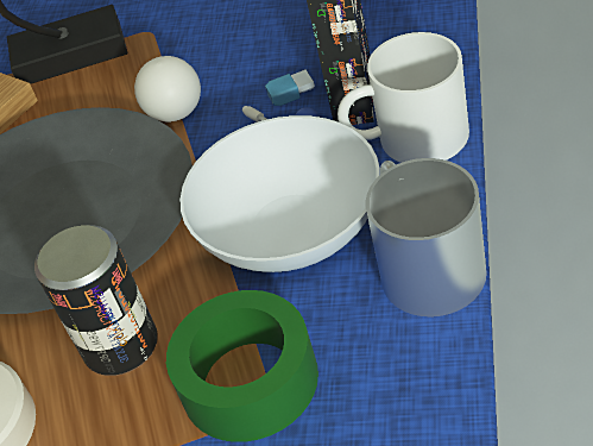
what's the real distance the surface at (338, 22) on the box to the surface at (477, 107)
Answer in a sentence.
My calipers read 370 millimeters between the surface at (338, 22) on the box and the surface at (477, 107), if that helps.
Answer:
That's given as 370 millimeters.
